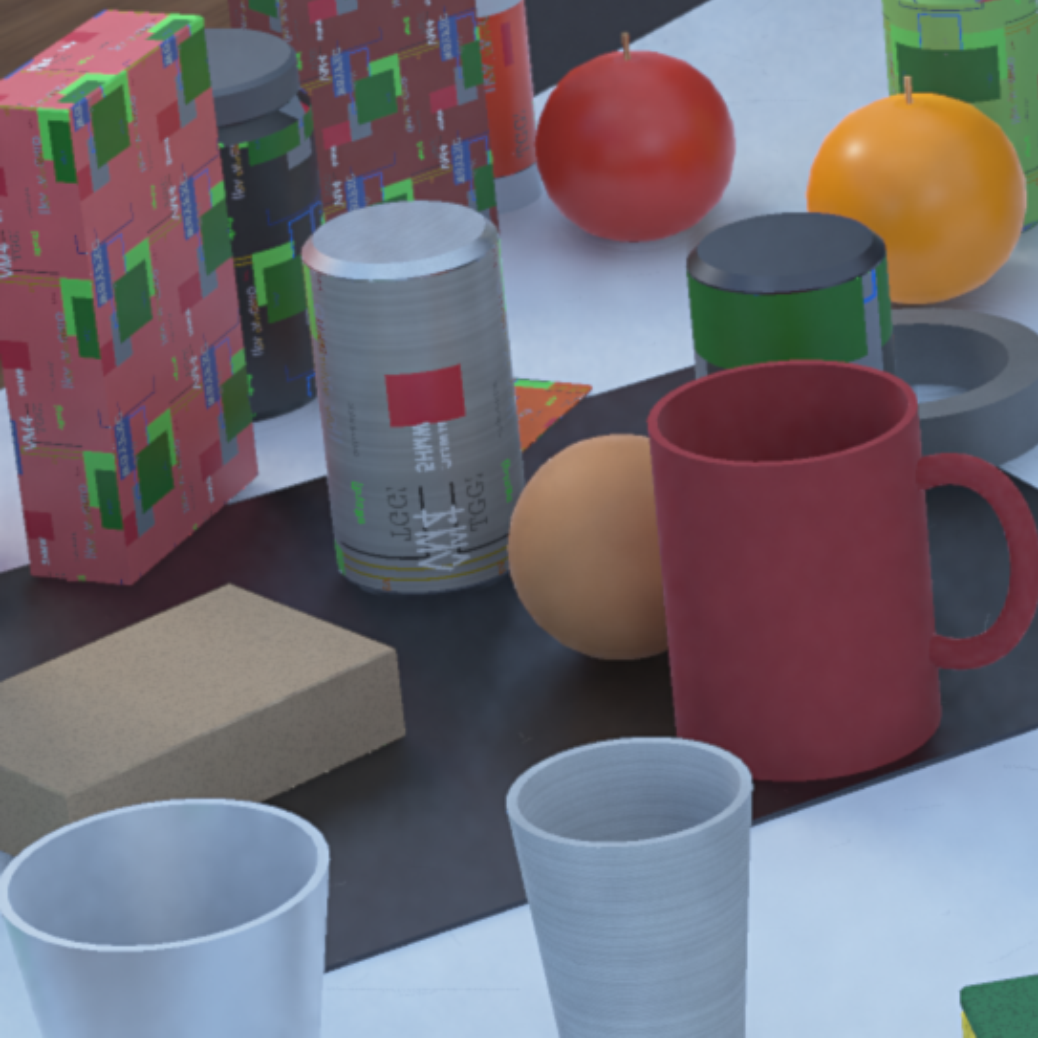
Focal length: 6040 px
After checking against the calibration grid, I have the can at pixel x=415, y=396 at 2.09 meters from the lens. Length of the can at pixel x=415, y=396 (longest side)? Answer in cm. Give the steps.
Distance ≈ 209.0 cm (your figure)
Edge pixels: (395, 202), (439, 597)
Size in the image = √((439 - 395)² + (597 - 202)²) = 397 px
Physical size = distance · size in the image / focal length = 209.0 · 397 / 6040 = 13.7 cm
